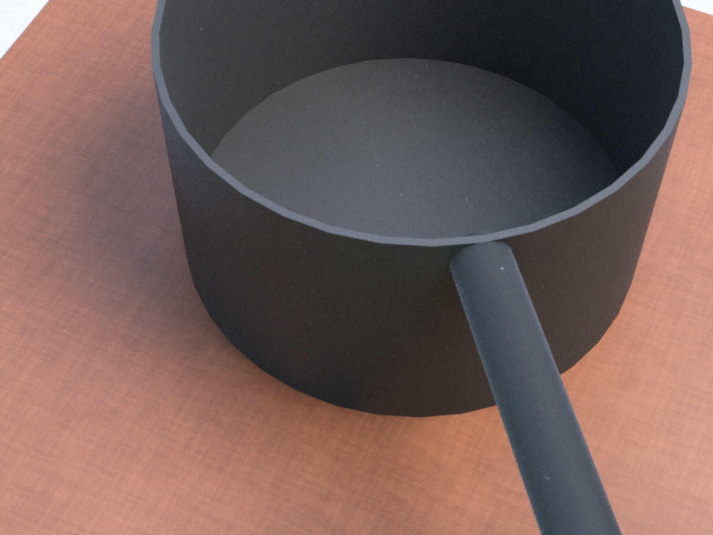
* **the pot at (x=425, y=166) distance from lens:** 68.8cm
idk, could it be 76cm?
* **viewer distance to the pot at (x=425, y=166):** 68.8cm
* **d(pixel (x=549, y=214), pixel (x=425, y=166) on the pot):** 5.9cm
